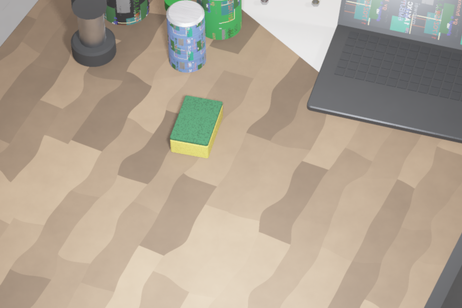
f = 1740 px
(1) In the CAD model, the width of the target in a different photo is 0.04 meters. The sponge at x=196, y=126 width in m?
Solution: 0.07 meters
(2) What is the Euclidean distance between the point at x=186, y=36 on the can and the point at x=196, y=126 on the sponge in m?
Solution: 0.17 meters
